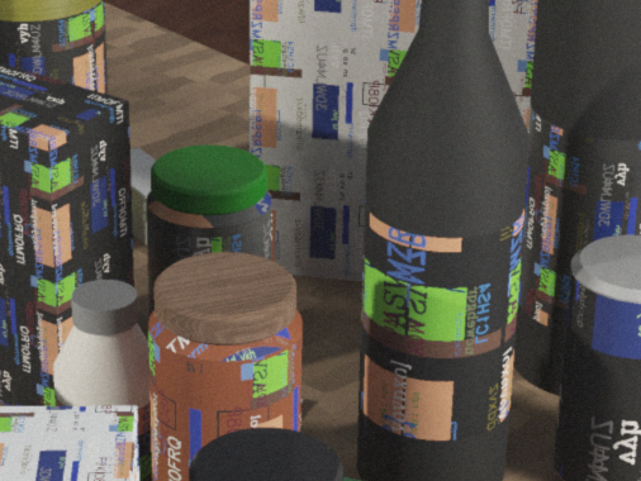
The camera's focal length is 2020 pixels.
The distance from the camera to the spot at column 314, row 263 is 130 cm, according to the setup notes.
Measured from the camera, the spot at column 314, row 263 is 130 cm away.
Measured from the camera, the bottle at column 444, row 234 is 100 cm away.
